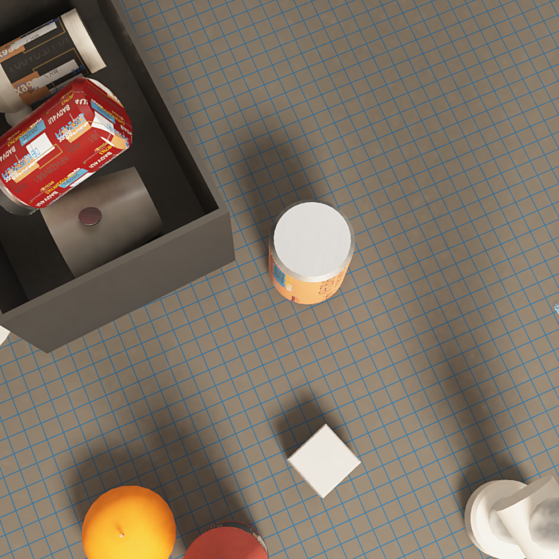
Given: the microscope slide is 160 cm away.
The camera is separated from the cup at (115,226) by 85.1 cm.
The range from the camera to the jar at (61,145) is 77.1 cm.
